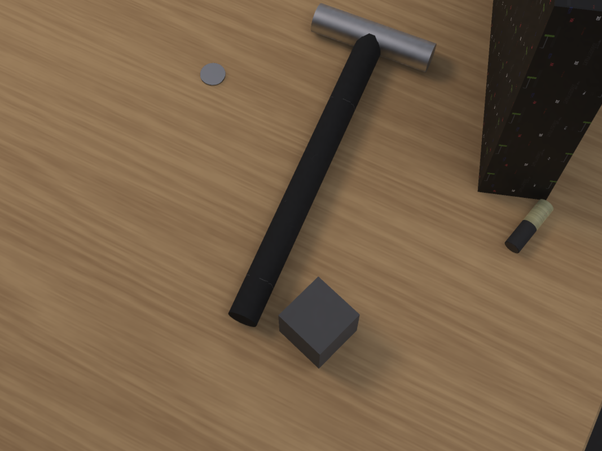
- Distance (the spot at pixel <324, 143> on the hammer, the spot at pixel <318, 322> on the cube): 0.16 m
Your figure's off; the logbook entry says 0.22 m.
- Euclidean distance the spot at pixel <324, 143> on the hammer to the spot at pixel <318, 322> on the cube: 0.22 m
